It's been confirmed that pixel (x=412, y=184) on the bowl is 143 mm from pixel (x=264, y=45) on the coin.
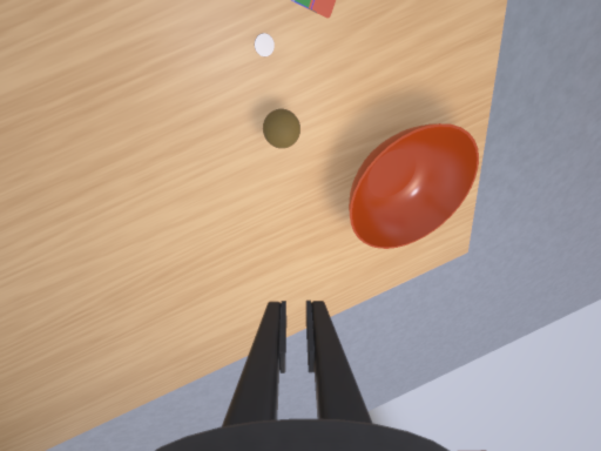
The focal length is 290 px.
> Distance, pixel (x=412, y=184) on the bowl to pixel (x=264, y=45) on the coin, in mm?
143 mm
